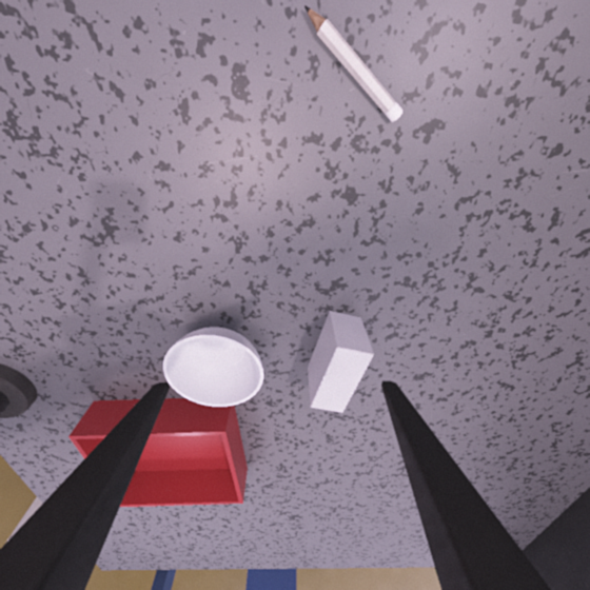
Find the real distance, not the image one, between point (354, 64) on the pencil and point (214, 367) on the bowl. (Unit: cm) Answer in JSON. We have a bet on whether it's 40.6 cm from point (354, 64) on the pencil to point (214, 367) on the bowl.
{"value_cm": 33.9}
